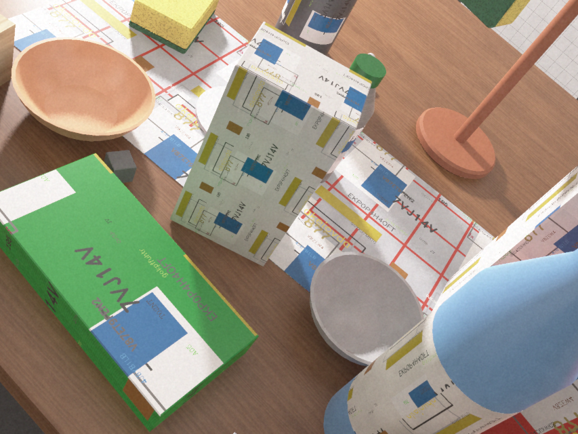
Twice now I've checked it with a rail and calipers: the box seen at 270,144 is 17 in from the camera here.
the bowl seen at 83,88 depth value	22.2 in.
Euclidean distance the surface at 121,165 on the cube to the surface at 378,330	10.2 in.
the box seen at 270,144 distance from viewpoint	17 in.
